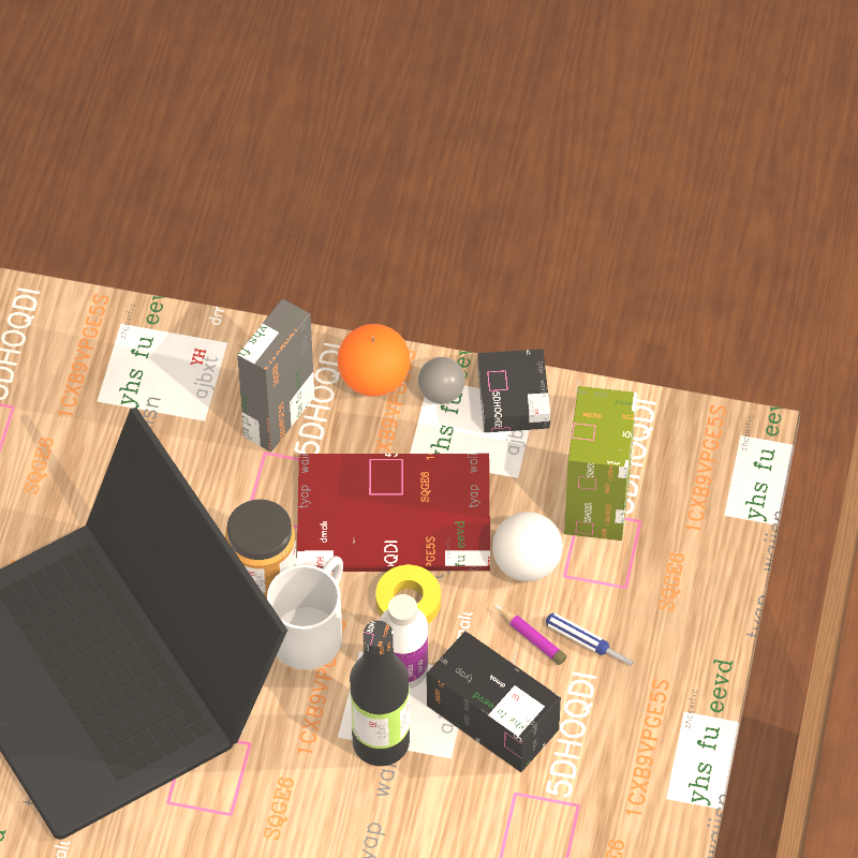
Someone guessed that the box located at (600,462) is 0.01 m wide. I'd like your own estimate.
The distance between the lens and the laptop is 4.3 m.
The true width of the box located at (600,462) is 0.07 m.
